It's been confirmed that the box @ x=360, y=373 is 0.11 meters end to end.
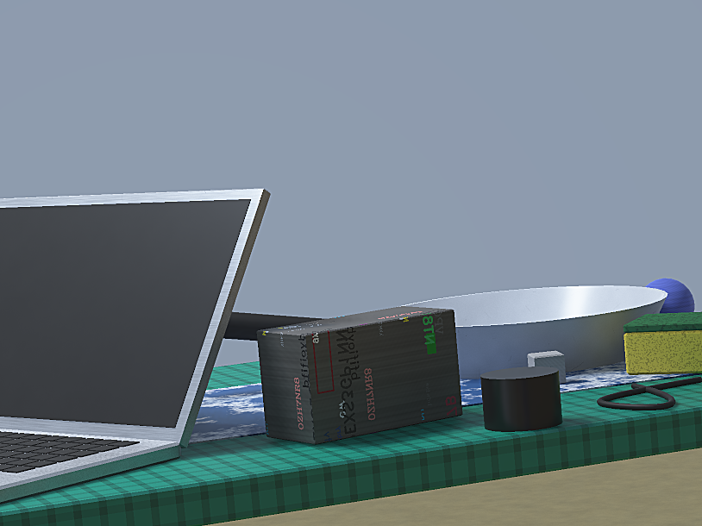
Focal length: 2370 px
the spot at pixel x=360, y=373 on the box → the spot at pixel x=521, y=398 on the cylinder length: 0.09 meters
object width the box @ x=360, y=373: 0.07 meters
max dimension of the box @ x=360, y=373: 0.11 meters
